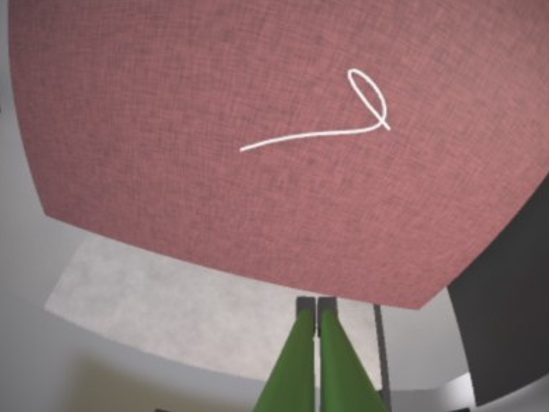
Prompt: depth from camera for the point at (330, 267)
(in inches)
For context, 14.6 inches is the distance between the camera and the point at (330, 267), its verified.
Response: The camera is separated from the point at (330, 267) by 14.6 inches.

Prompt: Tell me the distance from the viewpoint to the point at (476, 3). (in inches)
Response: The point at (476, 3) is at a depth of 5.7 inches.

